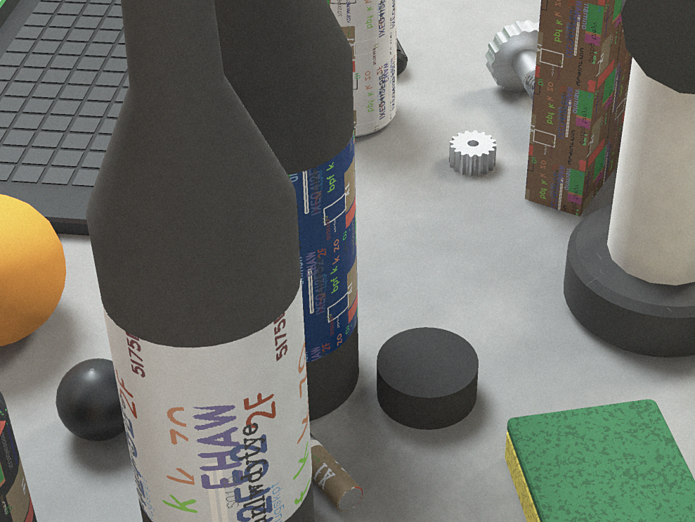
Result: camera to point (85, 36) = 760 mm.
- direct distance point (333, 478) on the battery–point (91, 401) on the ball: 100 mm.
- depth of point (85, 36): 760 mm.
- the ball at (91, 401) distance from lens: 500 mm.
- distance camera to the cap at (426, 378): 519 mm.
